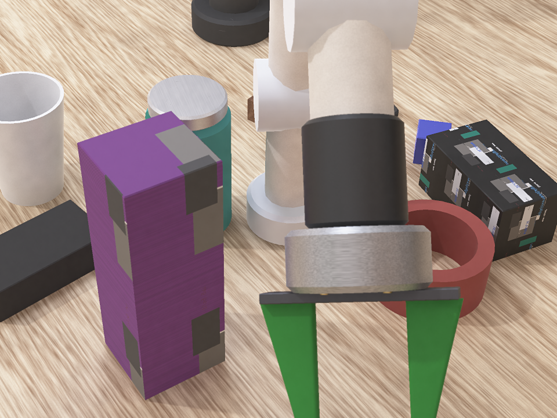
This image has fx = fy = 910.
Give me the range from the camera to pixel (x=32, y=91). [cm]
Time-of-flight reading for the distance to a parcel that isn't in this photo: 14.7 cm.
About 85.5 cm

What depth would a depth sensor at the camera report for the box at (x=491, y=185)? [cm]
About 80.7 cm

